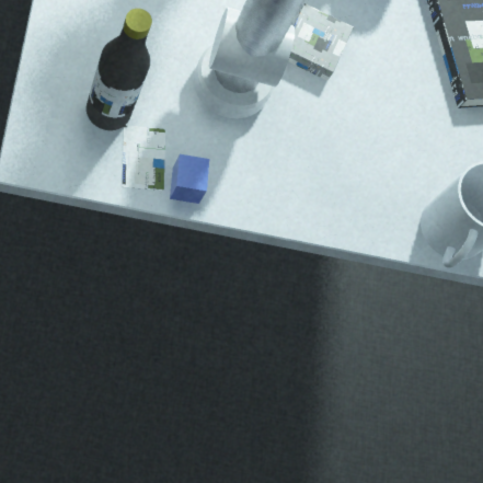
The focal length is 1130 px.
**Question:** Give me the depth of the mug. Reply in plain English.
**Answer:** Its depth is about 4.8 ft.

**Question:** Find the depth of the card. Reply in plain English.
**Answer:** It's roughly 4.7 ft from the lens.

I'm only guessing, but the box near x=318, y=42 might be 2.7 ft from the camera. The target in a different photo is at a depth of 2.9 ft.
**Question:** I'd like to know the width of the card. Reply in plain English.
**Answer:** 0.2 ft, roughly.

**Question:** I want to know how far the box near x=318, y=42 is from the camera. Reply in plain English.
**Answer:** It's about 5 ft away.

